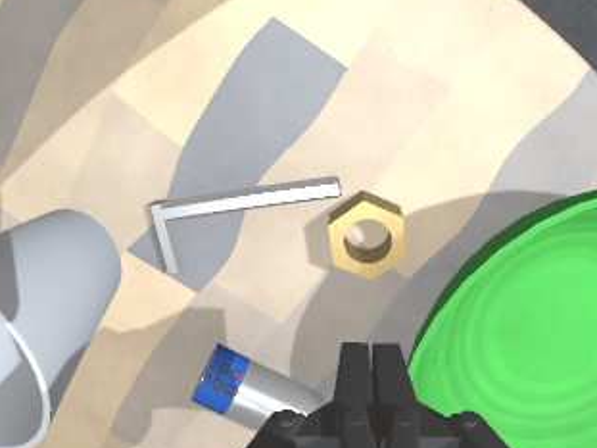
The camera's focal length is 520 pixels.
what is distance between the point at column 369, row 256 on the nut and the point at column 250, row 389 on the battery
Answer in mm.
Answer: It comes to 86 mm.
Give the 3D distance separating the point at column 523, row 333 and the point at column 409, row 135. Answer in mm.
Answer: About 118 mm, straight-line.
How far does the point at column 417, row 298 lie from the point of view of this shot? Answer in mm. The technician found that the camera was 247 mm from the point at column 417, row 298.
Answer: 247 mm, as you mentioned.
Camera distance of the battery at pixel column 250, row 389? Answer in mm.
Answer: Depth: 241 mm.
